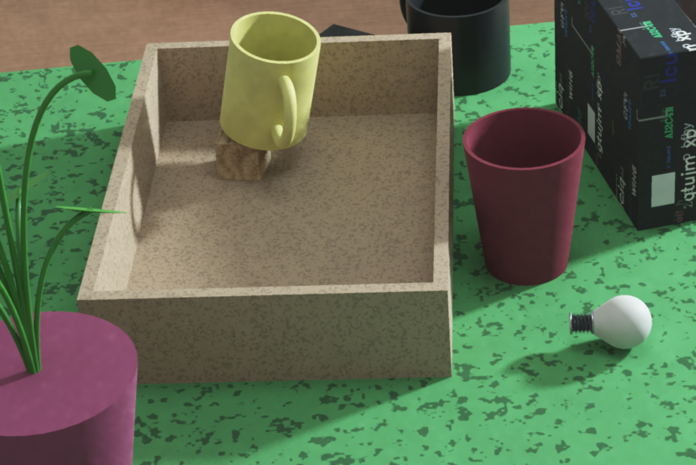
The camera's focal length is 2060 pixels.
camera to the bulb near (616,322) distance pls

1.46 m.

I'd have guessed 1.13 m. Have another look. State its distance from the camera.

1.46 m.

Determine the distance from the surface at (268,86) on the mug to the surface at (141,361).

0.28 m.

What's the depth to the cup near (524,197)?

1.5 m.

